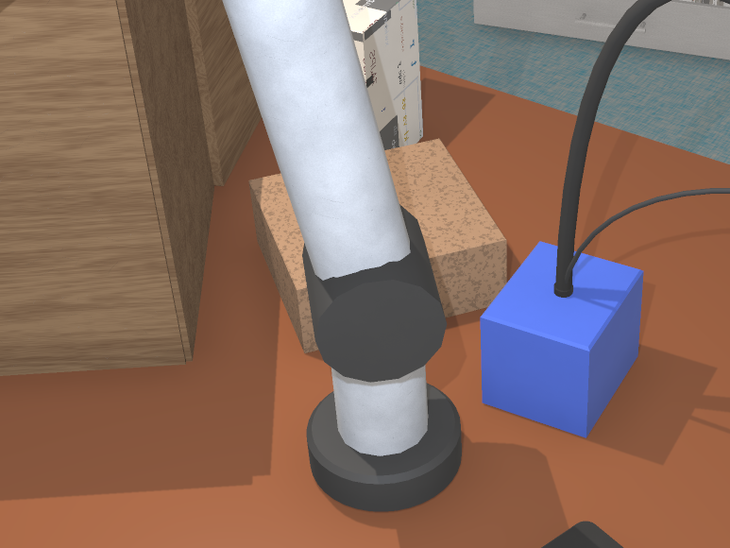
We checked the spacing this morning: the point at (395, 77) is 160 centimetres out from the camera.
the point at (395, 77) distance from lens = 160 centimetres.
